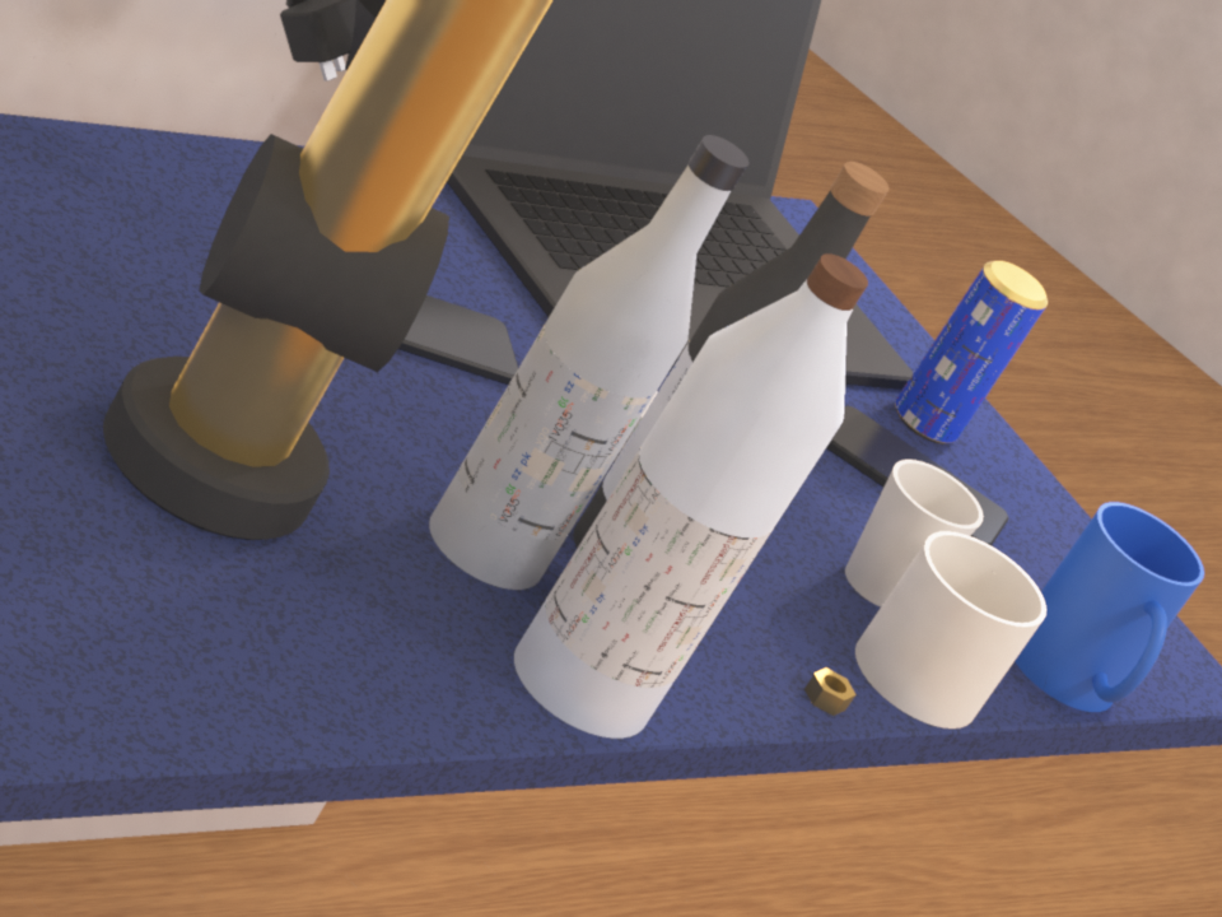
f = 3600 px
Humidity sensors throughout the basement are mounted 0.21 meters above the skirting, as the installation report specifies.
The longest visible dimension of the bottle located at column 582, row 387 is 0.31 meters.
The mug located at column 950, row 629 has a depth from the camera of 2.24 meters.
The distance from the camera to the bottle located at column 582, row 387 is 2.07 meters.
